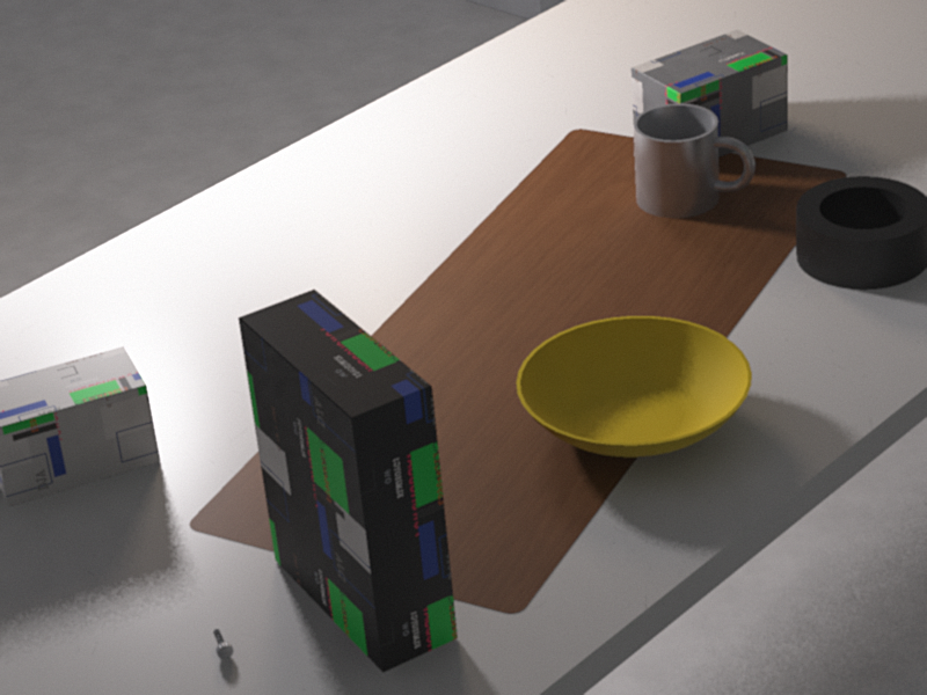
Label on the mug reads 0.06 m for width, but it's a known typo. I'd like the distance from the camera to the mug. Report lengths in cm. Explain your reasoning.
True size ≈ 10.6 cm
Opposite edges: (635, 161), (753, 161)
Size in pixels = 753 - 635 = 118 px
Focal length ≈ 2270 px
Depth = focal length · true size / size in pixels = 2270 · 10.6 / 118 = 203.9 cm
